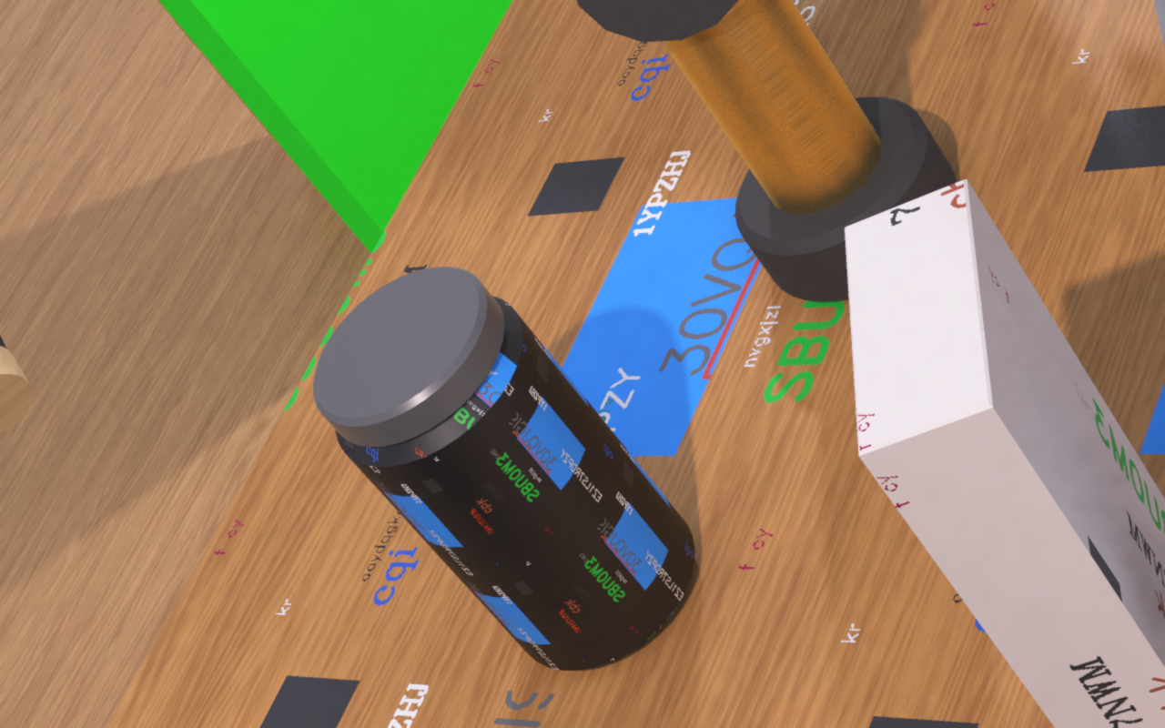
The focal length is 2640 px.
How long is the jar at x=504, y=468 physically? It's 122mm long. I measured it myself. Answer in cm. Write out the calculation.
Physical span = 12.2 cm (given)
There's nothing to calculate: the length is 12.2 cm.
